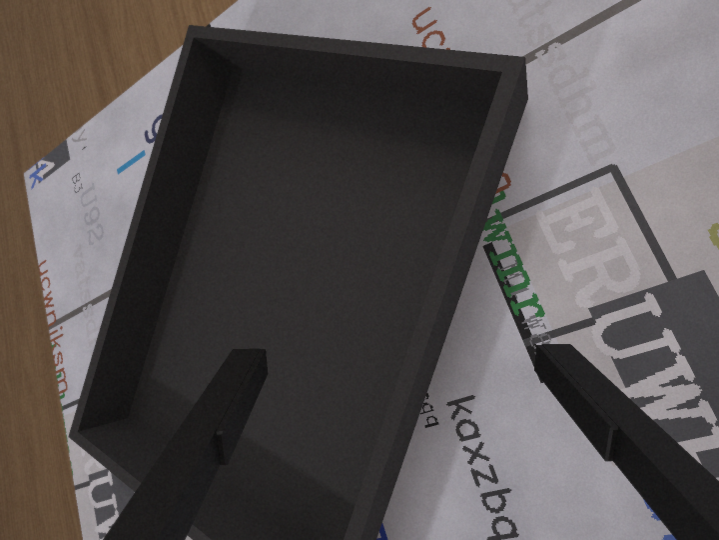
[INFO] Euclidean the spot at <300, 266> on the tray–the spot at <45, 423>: 179.4 centimetres
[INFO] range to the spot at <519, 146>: 21.9 centimetres
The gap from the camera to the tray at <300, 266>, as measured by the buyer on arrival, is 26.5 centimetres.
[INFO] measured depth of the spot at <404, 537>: 22.8 centimetres
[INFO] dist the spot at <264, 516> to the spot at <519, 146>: 26.8 centimetres
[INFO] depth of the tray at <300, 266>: 26.5 centimetres
